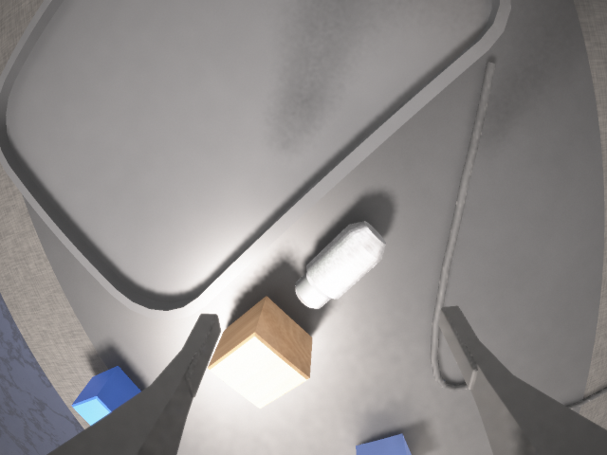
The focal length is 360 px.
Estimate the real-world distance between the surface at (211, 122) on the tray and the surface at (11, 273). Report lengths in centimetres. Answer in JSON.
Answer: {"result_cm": 20.9}
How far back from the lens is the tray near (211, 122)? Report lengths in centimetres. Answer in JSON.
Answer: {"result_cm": 17}
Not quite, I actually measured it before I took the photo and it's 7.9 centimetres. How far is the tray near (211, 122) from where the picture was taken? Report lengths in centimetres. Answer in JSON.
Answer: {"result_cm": 7.9}
